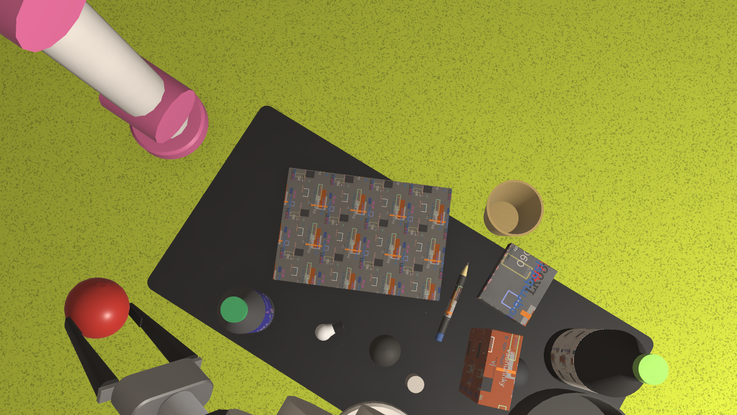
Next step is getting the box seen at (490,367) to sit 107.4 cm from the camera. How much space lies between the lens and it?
89.2 cm
